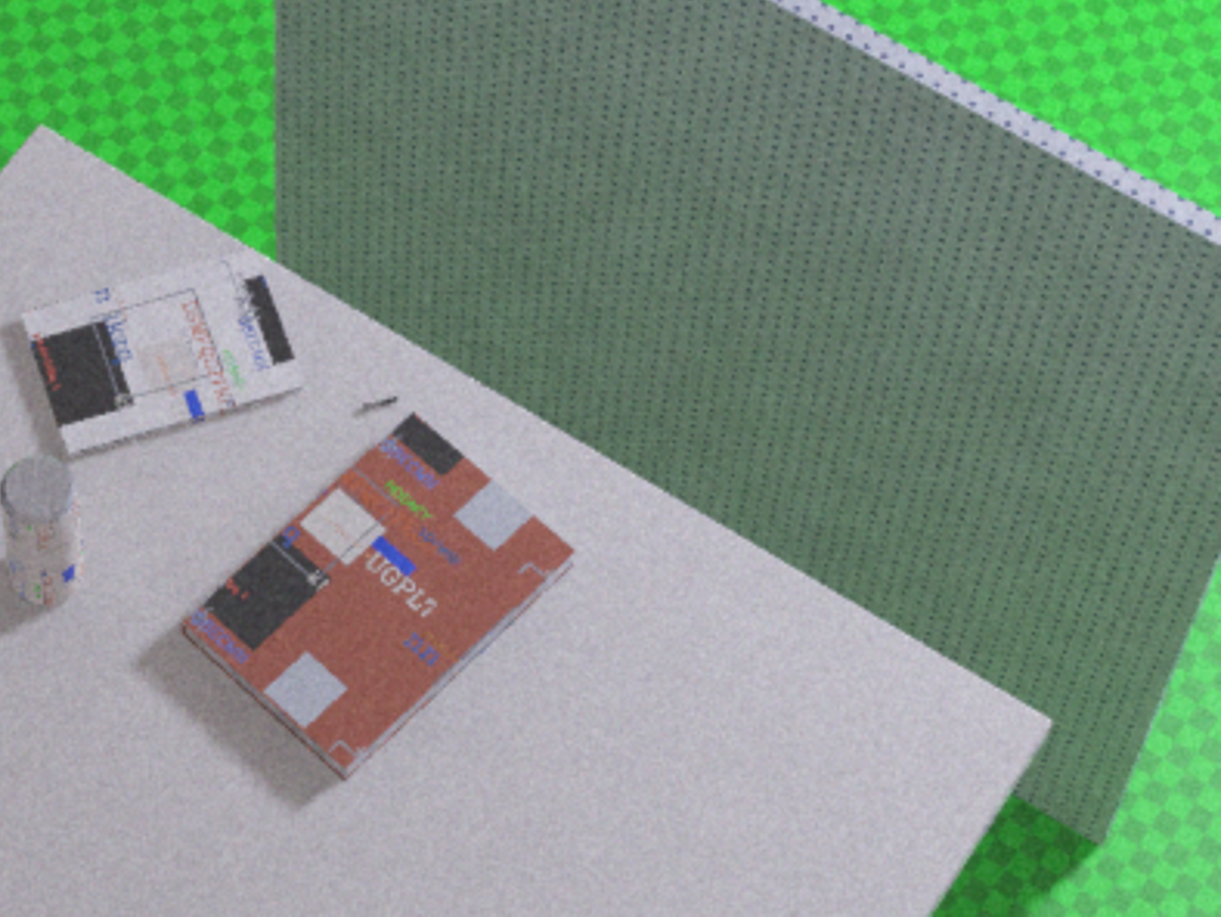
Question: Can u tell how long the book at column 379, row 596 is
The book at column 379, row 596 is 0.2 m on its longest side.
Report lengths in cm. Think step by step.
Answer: True size = 20.0 cm (your figure)
No estimate is needed, so the answer is 20.0 cm.
